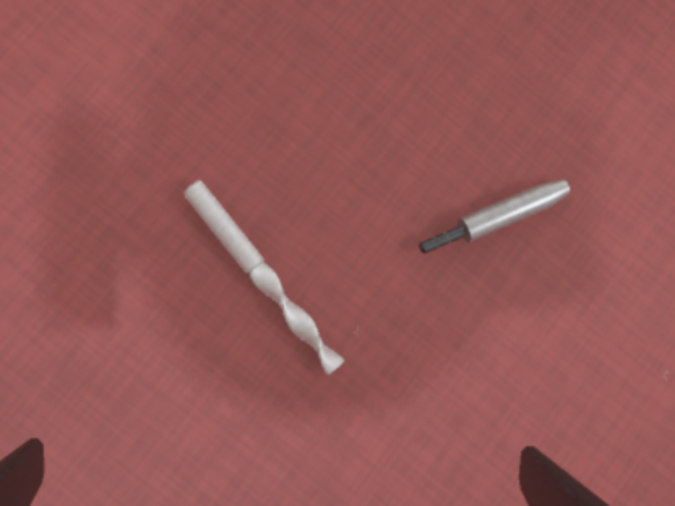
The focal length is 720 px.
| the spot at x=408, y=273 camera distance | 20.9 centimetres |
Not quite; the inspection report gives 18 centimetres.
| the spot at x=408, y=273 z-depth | 18 centimetres |
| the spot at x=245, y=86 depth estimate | 17.7 centimetres |
